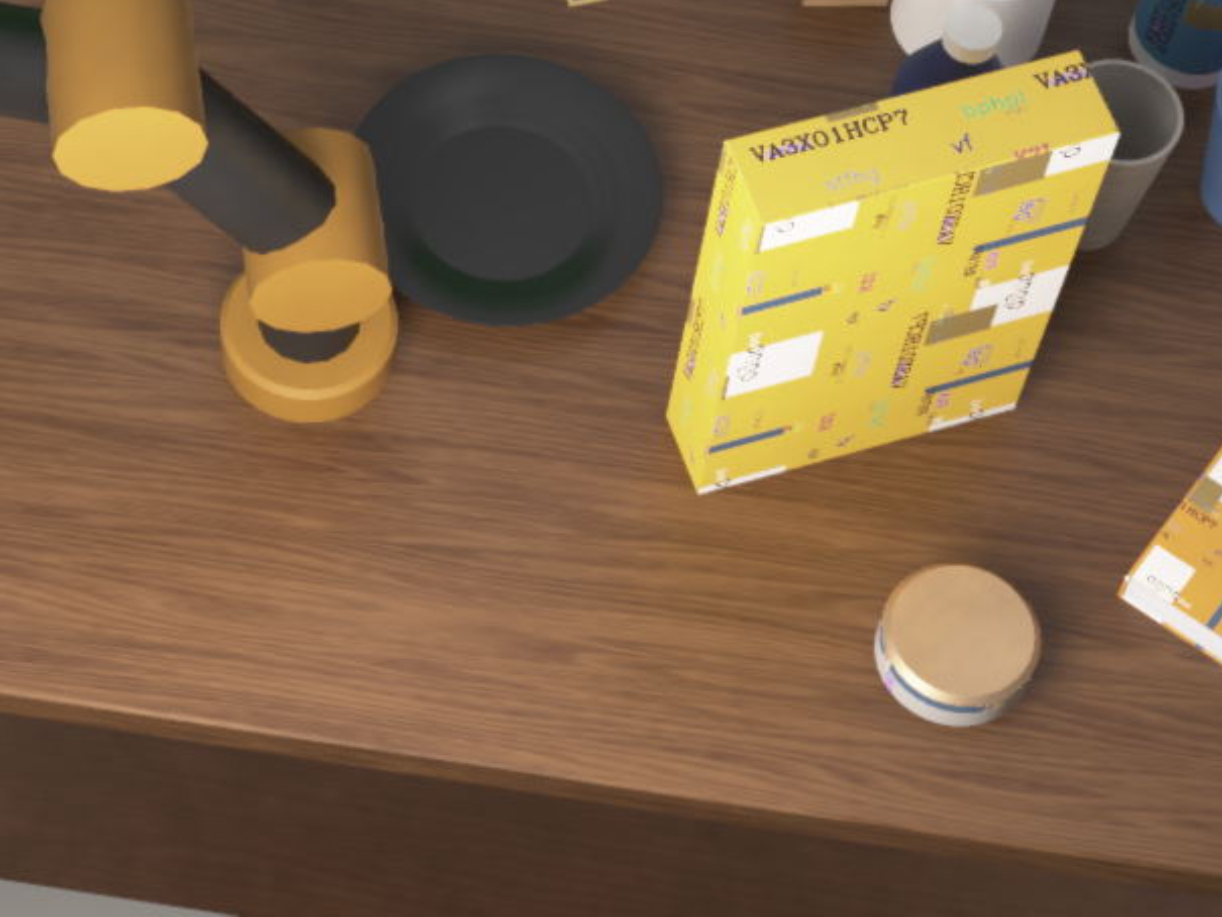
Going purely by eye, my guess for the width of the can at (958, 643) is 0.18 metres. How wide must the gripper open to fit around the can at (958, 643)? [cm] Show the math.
Distance ≈ 193.2 cm
Edge pixels: (881, 618), (1032, 669)
Apparent size = √((1032 − 881)² + (669 − 618)²) = 159 px
Focal length ≈ 3620 px
Real size = distance × apparent size ÷ focal length = 193.2 × 159 ÷ 3620 = 8.5 cm
